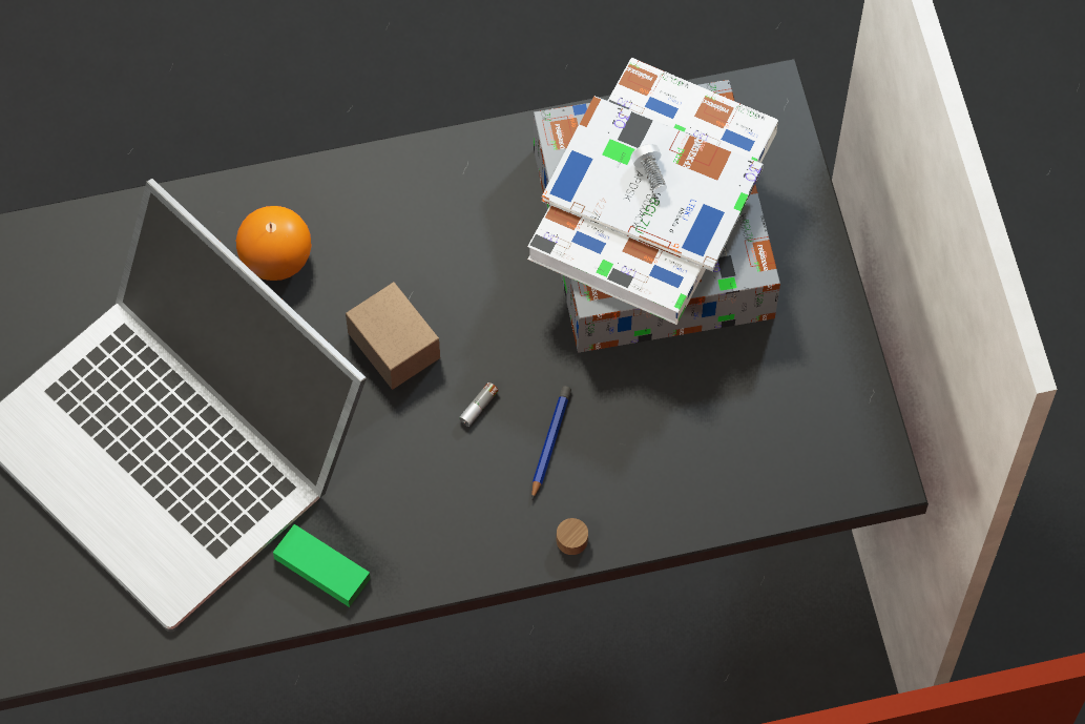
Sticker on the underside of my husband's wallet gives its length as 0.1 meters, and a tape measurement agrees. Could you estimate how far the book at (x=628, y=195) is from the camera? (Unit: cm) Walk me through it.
Physical size ≈ 19.2 cm
Opposite edges: (567, 148), (737, 217)
Size in pixels = √((737 − 567)² + (217 − 148)²) = 183 px
Focal length ≈ 3140 px
Distance from the camera = focal length × physical size ÷ size in pixels = 3140 × 19.2 ÷ 183 = 329.4 cm
